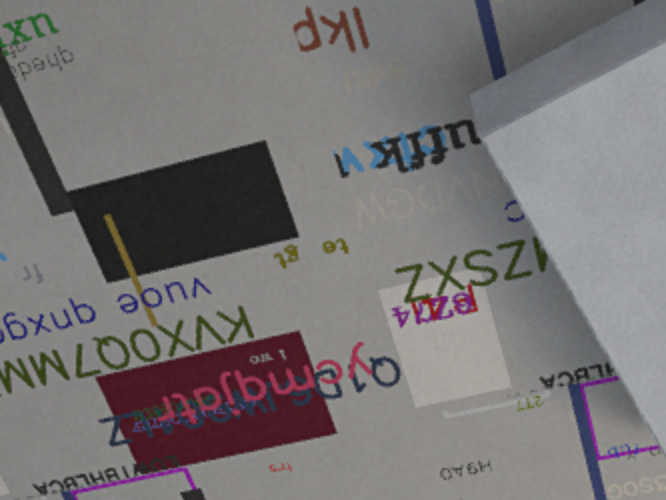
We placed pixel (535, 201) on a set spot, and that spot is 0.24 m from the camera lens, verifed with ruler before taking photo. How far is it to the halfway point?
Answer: 0.12 m
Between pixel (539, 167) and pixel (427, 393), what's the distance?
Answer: About 0.104 m
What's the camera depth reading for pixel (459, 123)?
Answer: About 0.266 m
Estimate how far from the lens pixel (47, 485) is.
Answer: About 0.339 m
